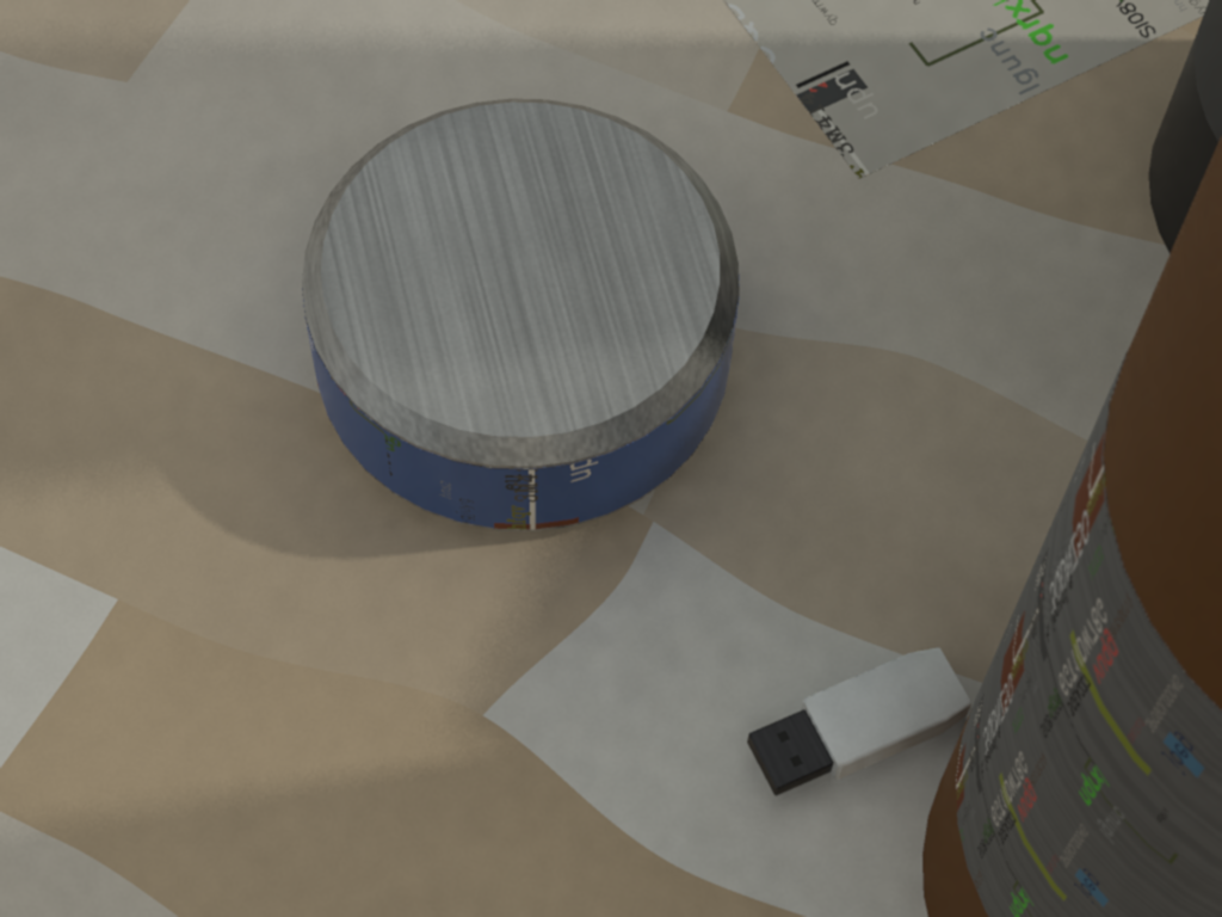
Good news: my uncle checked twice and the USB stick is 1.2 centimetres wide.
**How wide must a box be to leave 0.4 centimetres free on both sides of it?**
2 centimetres

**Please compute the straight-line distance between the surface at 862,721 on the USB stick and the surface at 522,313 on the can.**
7.4 centimetres

